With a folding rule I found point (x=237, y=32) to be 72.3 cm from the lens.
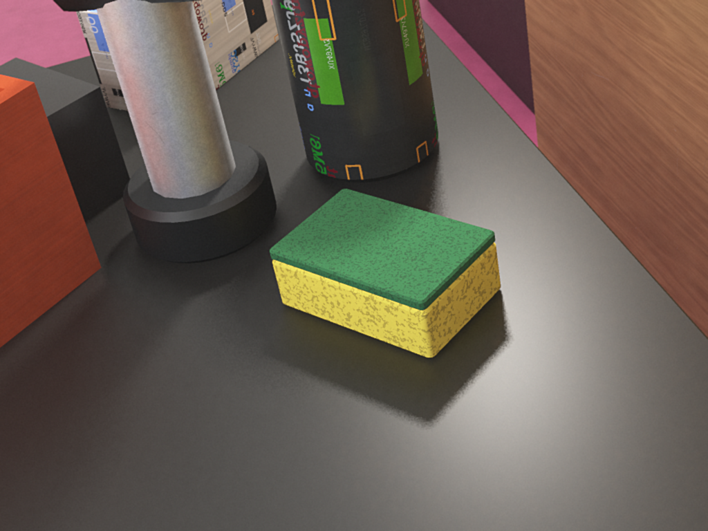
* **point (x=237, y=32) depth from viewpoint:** 72.3 cm
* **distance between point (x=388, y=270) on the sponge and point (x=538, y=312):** 6.6 cm
